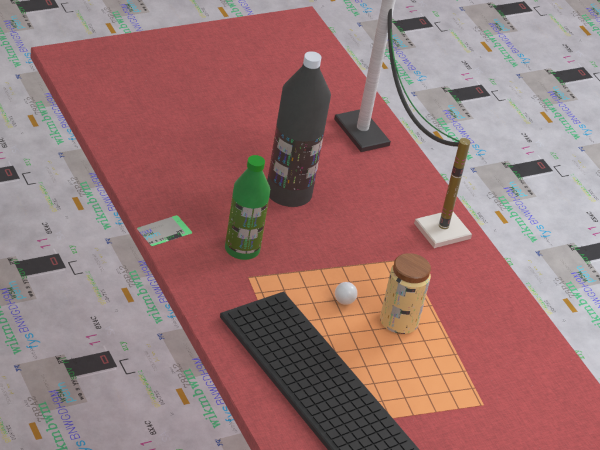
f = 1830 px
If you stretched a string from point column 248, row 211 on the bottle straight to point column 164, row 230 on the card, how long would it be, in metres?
~0.2 m.
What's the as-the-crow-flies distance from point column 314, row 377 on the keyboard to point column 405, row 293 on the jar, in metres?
~0.2 m.
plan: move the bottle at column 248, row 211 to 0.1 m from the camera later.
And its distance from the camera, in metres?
~3.2 m.
